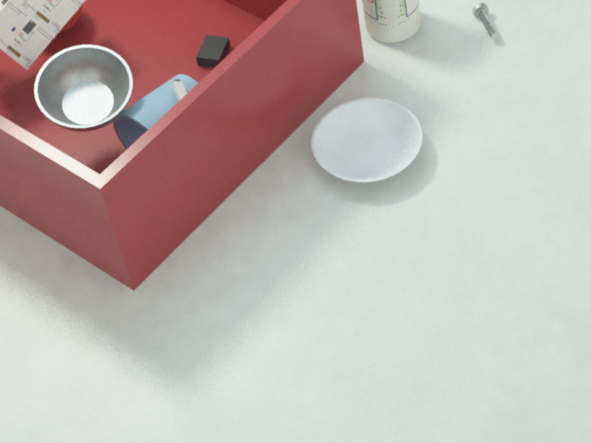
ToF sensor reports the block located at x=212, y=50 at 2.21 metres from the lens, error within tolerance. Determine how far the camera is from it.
2.21 metres.
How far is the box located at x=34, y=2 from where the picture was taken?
2.14 metres.
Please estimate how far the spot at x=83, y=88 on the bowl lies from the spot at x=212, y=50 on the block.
0.21 metres.
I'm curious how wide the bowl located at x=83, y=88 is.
0.12 metres.
